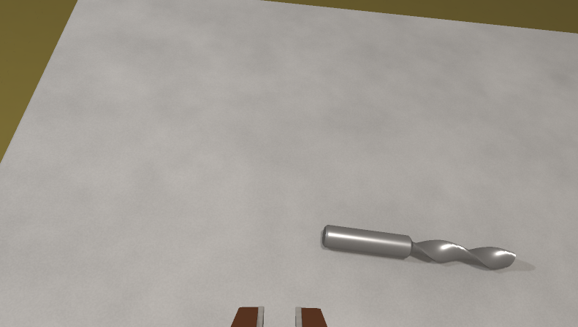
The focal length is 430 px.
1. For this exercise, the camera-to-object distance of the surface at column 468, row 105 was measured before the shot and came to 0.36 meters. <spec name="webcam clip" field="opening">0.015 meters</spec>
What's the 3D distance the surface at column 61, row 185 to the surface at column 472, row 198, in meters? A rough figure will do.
0.27 meters
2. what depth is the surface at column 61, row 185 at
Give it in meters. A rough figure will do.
0.26 meters
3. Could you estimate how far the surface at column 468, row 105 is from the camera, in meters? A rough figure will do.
0.36 meters
